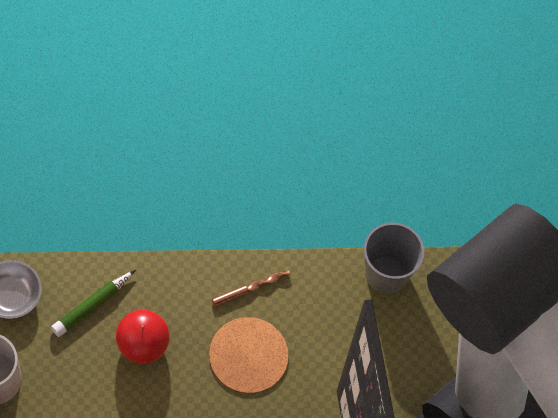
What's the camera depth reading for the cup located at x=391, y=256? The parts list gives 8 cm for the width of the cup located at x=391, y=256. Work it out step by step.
Actual size: about 8.0 cm (from the question)
Endpoints: (367, 281), (412, 229)
Apparent size = sqrt((412 - 367)^2 + (281 - 229)^2) = 69 px
Focal length: about 1910 px
Depth = focal length * actual size / apparent size = 1910 * 8.0 / 69 = 221.4 cm
